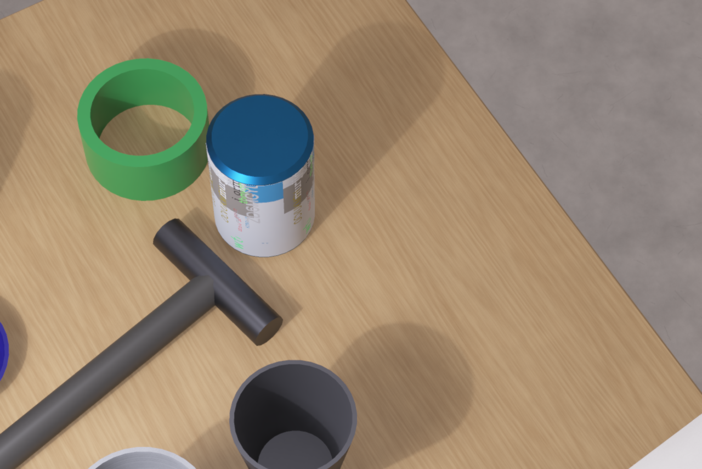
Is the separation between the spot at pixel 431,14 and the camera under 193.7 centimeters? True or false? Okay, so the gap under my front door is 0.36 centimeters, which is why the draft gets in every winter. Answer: False.
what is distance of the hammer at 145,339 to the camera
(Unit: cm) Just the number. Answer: 118.7
